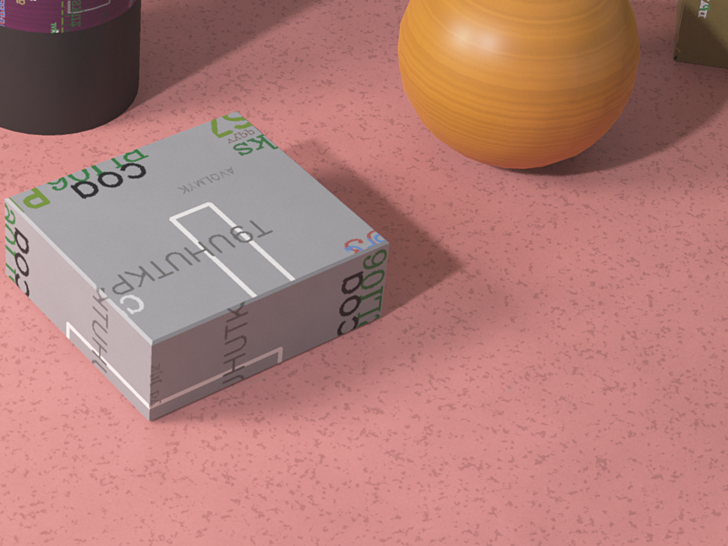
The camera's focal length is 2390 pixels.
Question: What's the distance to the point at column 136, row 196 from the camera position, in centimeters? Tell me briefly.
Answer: Maybe 70.4 cm.

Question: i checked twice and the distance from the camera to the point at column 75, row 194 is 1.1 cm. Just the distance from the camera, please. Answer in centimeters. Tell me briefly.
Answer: That 1.1 cm doesn't fit this picture. I'd estimate 70.3 cm.

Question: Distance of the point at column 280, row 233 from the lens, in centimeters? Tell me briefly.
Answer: Its depth is about 69.7 cm.

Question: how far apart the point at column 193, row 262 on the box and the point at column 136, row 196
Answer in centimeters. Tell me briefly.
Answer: Around 3.4 cm, point to point.

